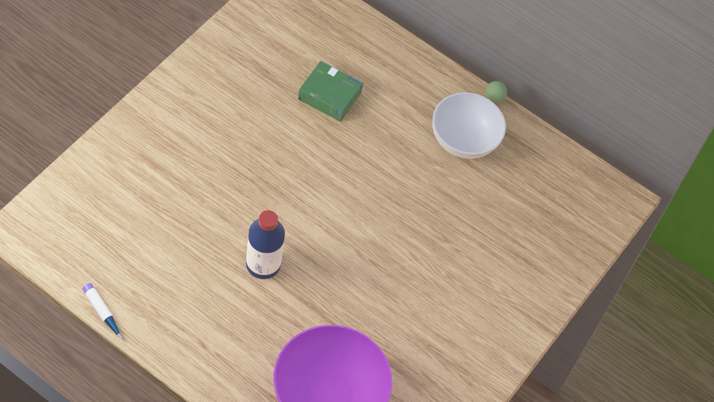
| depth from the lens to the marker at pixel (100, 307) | 2.25 metres |
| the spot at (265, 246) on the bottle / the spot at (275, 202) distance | 0.18 metres |
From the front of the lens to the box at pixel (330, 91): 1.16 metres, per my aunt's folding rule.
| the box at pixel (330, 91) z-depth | 1.16 metres |
